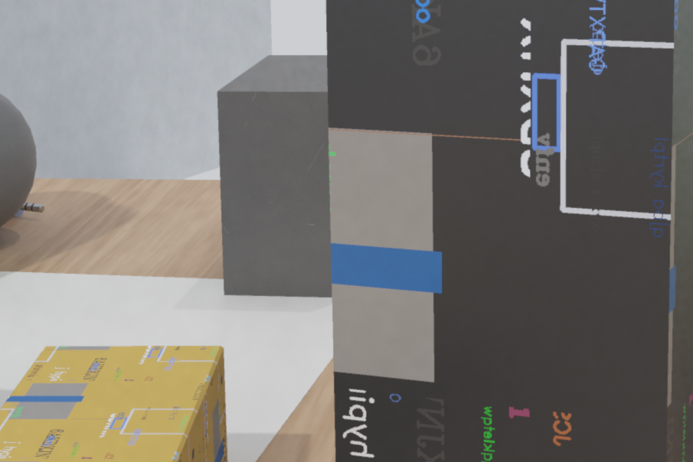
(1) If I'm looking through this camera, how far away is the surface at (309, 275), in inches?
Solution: 27.7 inches
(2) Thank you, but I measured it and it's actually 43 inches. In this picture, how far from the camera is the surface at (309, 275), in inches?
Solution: 43 inches
